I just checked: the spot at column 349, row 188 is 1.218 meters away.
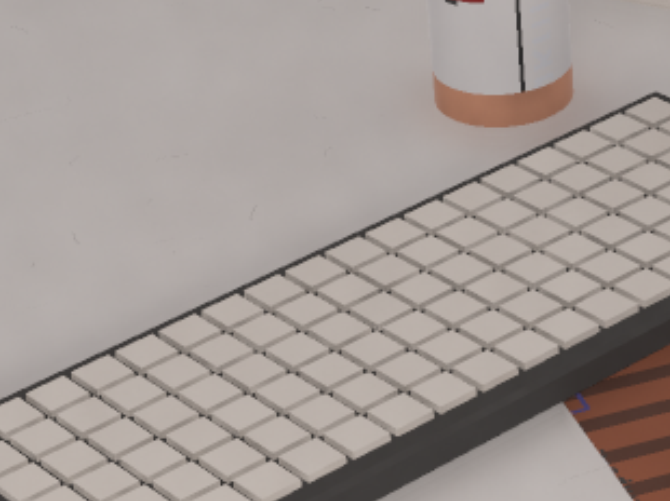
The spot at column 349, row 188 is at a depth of 1.218 meters.
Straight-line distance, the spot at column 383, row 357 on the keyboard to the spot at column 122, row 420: 0.094 meters.
